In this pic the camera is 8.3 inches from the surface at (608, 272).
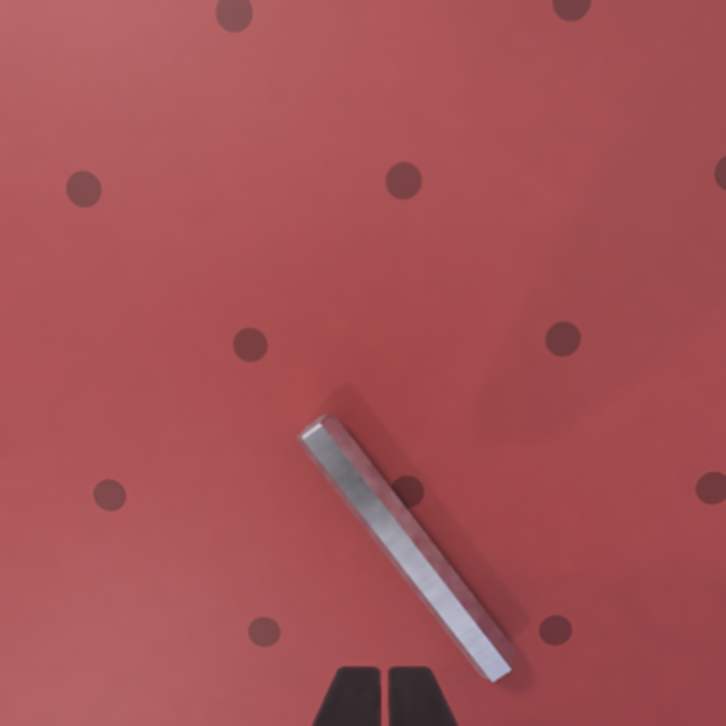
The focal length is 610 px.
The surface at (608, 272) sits 8.3 inches from the camera.
